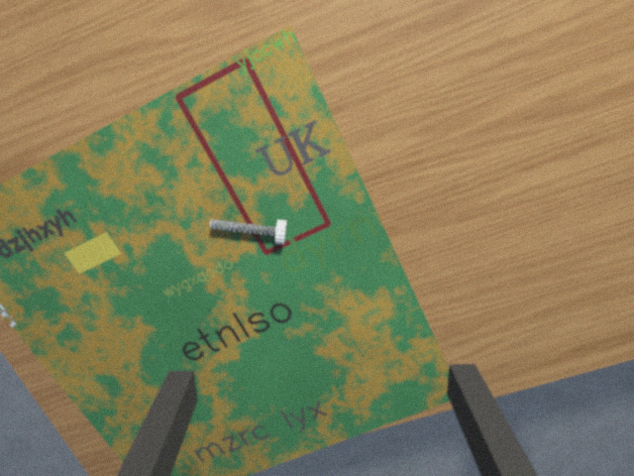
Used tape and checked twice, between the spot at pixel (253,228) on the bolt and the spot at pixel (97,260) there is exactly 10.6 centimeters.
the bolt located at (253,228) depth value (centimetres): 26.7
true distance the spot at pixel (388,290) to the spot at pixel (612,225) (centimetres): 14.2
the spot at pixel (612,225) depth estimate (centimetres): 27.3
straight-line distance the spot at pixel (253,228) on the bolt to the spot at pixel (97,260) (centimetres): 10.6
